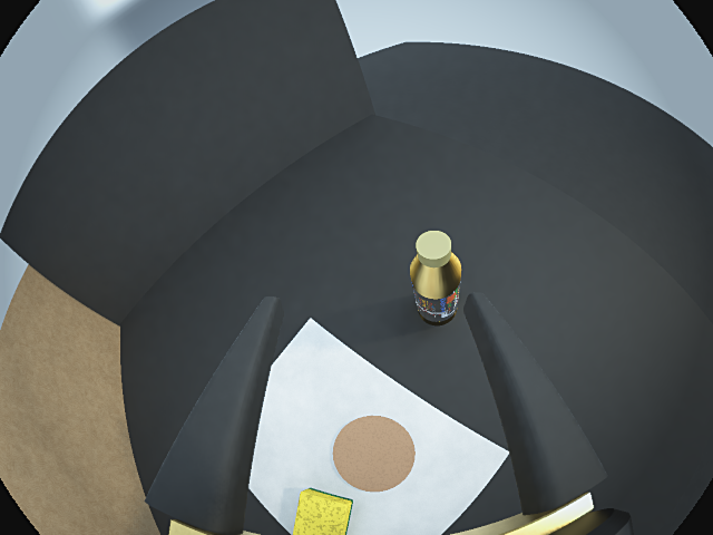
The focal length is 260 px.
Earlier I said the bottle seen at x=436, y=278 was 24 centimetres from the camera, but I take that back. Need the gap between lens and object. 21.8 centimetres
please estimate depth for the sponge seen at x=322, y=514 18.6 centimetres
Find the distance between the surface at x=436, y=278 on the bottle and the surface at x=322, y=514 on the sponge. 28.1 centimetres
